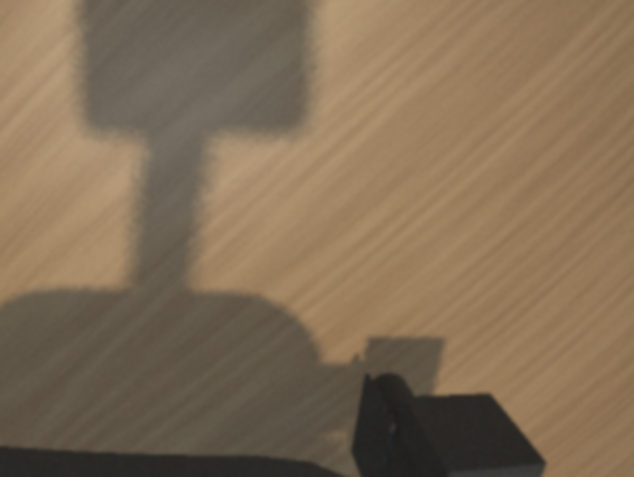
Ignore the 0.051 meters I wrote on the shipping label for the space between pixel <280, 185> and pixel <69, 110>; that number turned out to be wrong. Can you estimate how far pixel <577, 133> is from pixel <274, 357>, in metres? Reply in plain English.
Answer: 0.095 meters
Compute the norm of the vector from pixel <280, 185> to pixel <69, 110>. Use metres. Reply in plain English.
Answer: Roughly 0.049 meters.
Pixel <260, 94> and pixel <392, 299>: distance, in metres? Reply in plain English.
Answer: It comes to 0.059 meters.
